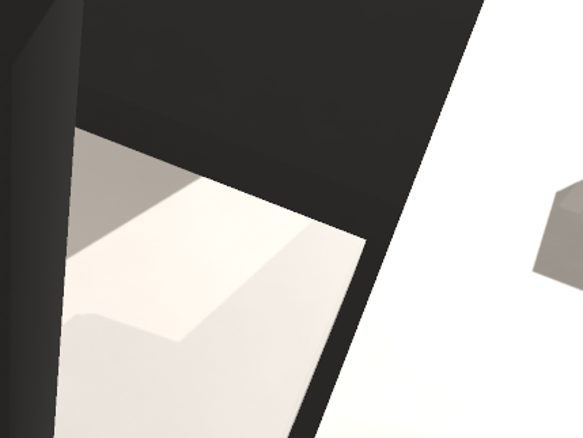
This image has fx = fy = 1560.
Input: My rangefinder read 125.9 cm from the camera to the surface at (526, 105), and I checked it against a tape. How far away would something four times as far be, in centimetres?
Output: 503.6
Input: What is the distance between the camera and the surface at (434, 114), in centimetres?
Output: 63.3
